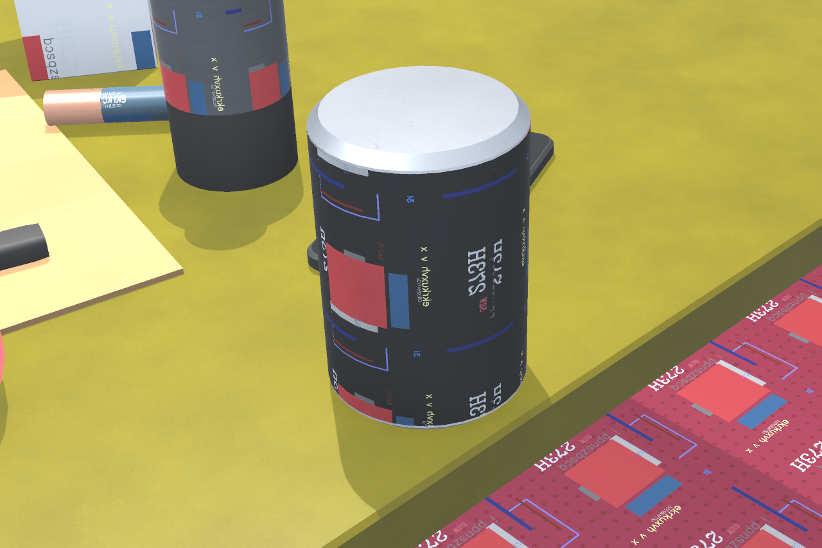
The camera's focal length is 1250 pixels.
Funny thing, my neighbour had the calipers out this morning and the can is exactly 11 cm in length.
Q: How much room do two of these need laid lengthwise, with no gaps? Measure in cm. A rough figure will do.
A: 22
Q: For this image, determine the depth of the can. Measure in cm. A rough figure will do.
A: 34
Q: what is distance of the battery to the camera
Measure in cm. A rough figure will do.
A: 56
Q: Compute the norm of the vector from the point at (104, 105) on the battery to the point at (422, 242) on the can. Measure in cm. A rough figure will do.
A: 27
